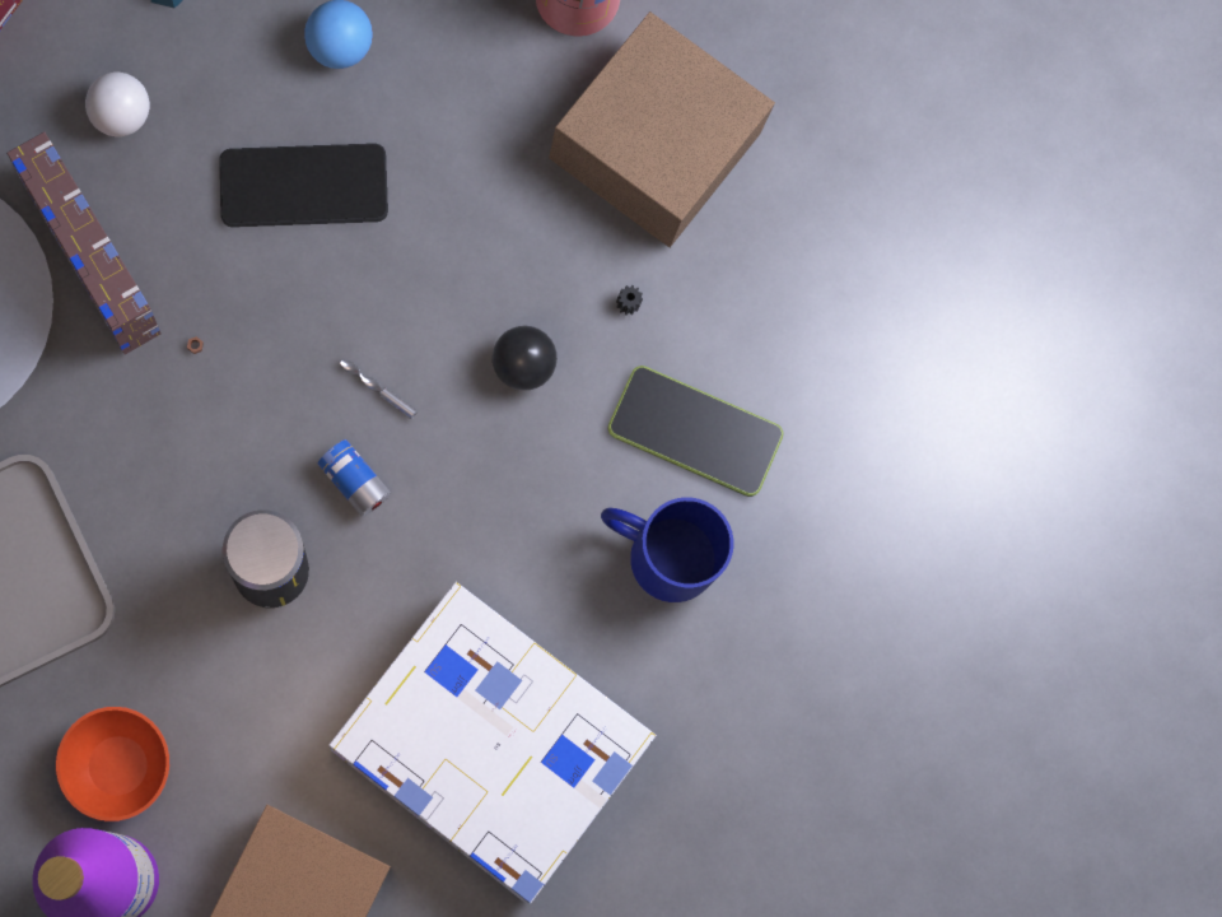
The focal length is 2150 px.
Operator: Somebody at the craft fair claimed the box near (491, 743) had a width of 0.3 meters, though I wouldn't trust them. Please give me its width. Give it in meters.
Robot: 0.2
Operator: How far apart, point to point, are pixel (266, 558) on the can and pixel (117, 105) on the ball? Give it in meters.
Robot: 0.4
